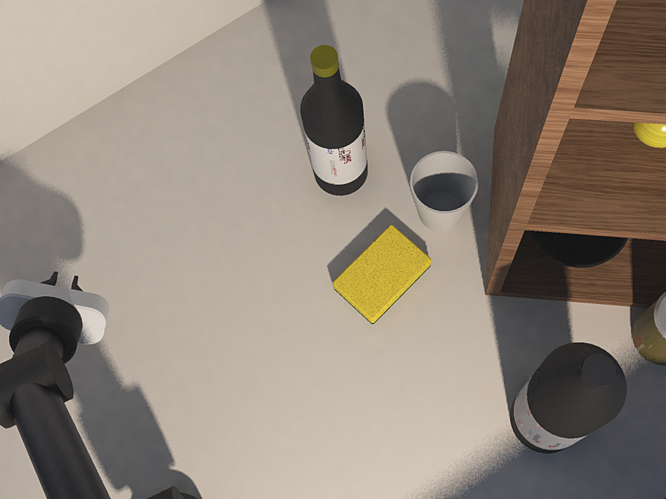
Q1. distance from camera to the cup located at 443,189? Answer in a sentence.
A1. Along the camera's viewing axis, the cup located at 443,189 is 1.197 meters out.

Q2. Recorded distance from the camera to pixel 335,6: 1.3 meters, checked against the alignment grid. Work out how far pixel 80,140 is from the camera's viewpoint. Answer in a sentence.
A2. The camera sees pixel 80,140 at a depth of 1.257 meters.

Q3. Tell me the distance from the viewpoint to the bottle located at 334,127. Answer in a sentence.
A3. Along the camera's viewing axis, the bottle located at 334,127 is 1.018 meters out.

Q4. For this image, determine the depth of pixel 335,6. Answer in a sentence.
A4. Relative to the camera, pixel 335,6 sits at a depth of 1.3 meters.

